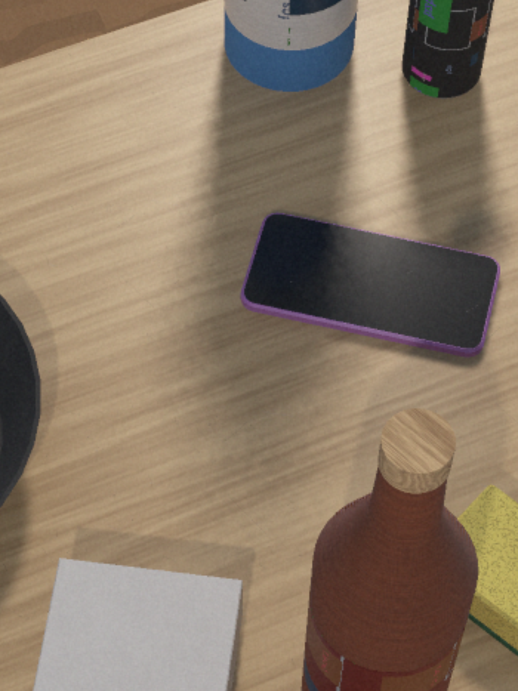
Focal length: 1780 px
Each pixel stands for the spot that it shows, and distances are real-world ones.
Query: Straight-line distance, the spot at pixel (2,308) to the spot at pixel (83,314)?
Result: 0.066 m.
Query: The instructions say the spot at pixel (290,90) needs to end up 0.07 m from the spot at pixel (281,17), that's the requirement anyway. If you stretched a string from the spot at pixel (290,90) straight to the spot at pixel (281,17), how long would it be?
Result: 0.069 m.
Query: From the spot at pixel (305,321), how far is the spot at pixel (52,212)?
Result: 0.181 m.
